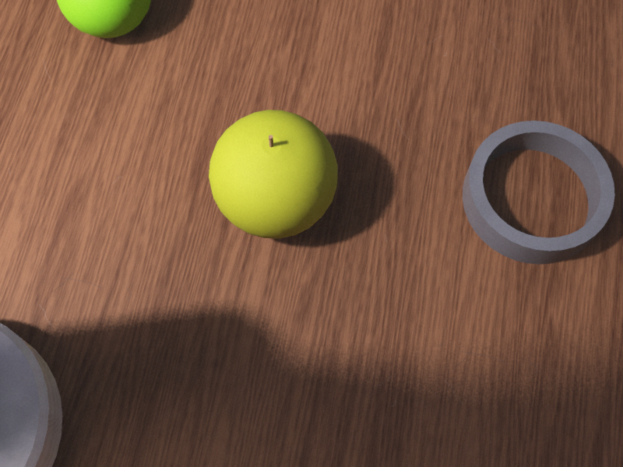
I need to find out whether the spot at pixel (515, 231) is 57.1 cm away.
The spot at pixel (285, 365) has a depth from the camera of 48.4 cm.
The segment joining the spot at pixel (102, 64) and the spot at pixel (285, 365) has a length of 25.8 cm.
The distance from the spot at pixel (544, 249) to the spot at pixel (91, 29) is 33.9 cm.
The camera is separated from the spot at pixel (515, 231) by 49.4 cm.
